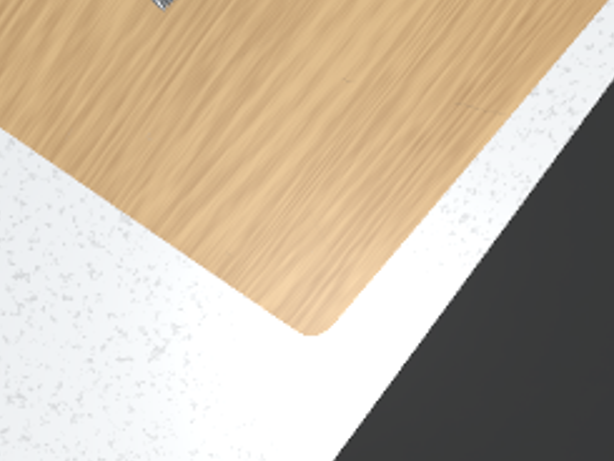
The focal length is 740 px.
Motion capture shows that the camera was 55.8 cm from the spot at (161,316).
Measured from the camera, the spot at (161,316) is 55.8 cm away.
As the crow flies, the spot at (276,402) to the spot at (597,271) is 171.6 cm.
